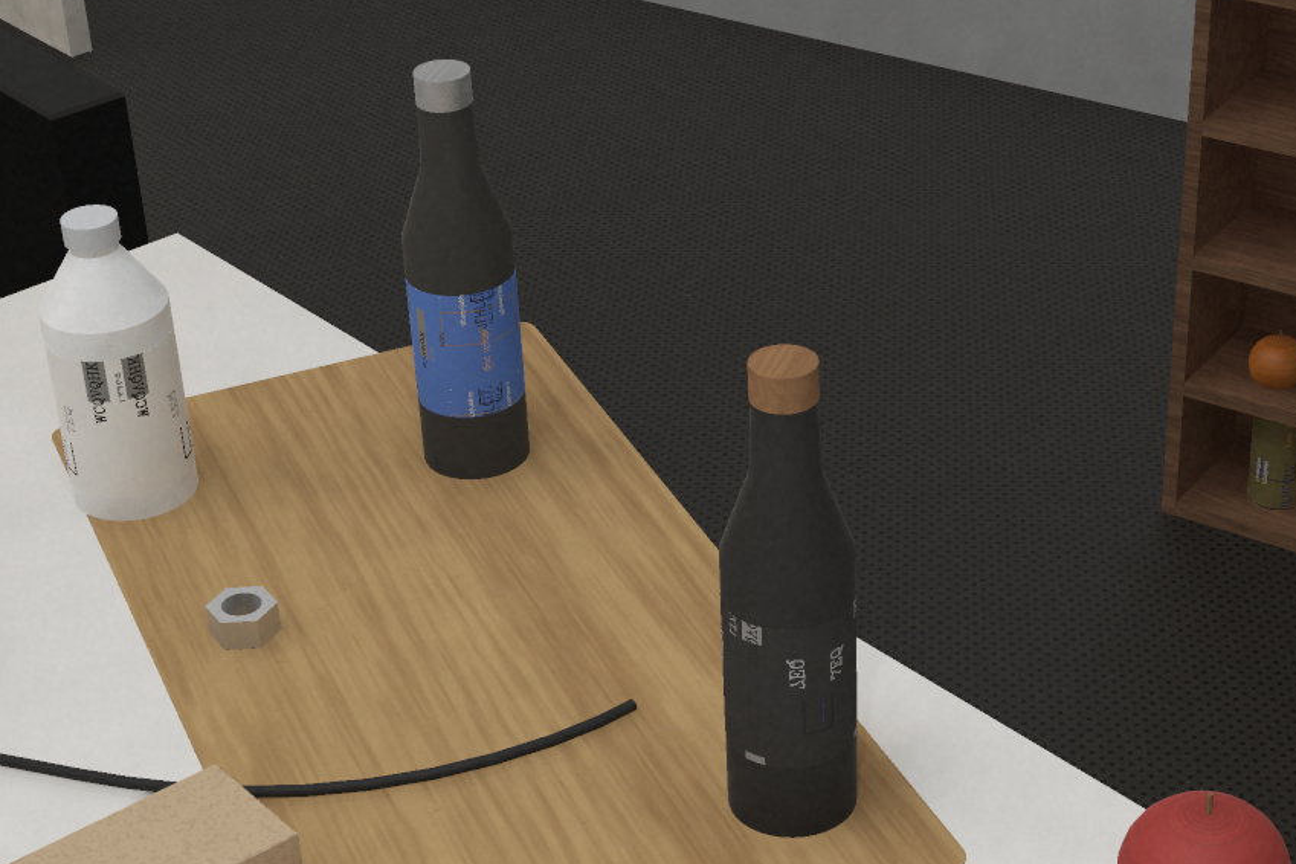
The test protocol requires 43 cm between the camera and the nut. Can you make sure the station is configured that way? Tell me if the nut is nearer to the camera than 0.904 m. no
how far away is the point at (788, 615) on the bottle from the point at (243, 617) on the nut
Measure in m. 0.338 m
